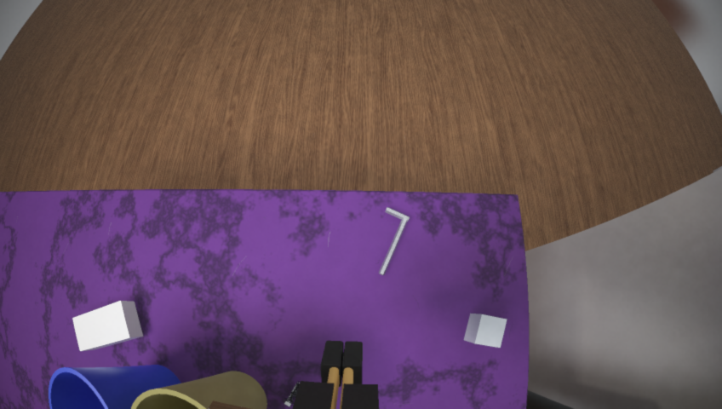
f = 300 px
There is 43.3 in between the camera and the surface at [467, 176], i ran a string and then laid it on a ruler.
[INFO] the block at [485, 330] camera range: 7.9 in
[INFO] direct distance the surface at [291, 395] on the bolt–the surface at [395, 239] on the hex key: 5.9 in
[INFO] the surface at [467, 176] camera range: 43.3 in
